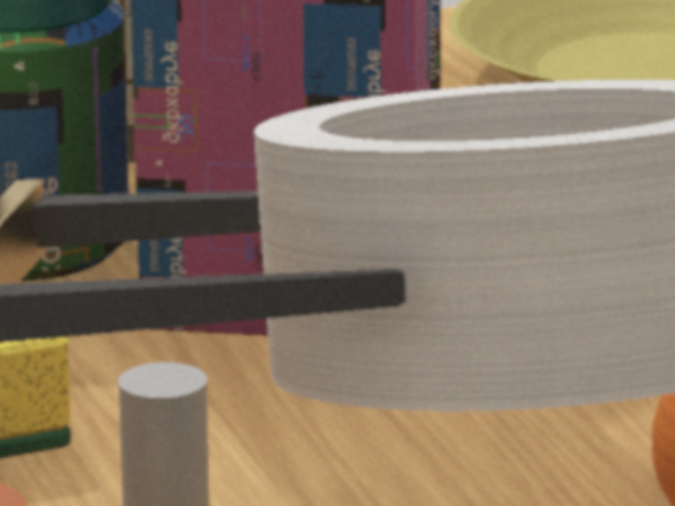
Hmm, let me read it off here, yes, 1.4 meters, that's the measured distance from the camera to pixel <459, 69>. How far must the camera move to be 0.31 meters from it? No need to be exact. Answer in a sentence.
That would be 1.09 meters.
